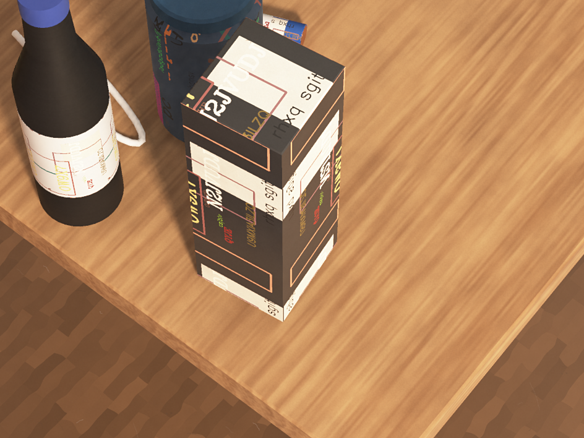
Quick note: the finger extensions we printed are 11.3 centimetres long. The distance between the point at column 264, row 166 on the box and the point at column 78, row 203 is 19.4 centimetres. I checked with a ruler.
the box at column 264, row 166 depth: 91.6 centimetres.
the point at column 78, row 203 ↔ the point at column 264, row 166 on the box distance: 19.4 centimetres.
